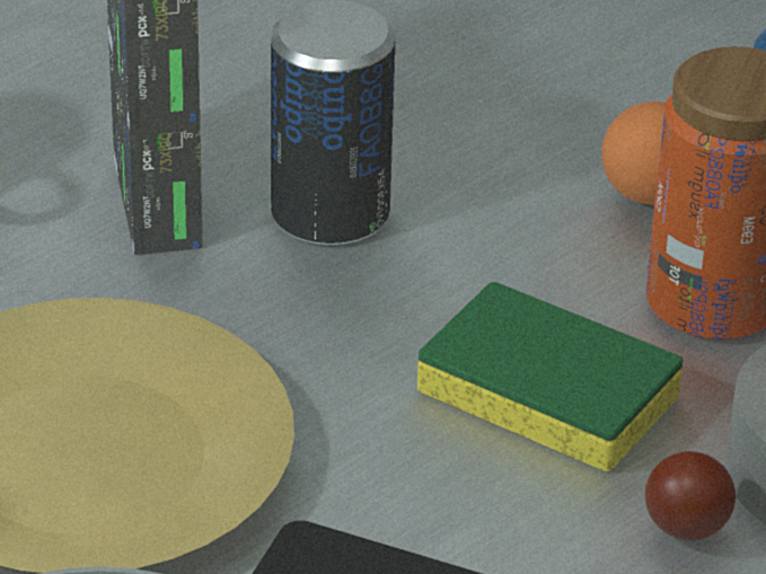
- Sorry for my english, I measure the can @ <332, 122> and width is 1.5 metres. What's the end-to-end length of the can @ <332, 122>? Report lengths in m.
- approximately 0.13 metres
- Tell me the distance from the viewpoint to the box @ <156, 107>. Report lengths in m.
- approximately 1.54 metres
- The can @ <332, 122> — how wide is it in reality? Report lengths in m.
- About 0.06 metres, going by the photo. Is 1.5 metres a typo?
